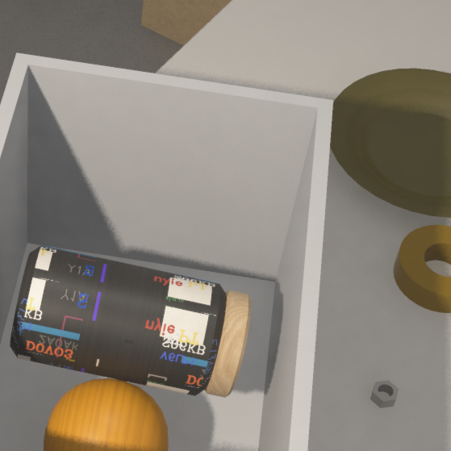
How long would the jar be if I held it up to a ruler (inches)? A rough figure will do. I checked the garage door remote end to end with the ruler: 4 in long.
5 in.

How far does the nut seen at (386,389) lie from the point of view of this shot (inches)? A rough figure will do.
34 in.

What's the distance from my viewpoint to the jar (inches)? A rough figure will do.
29 in.

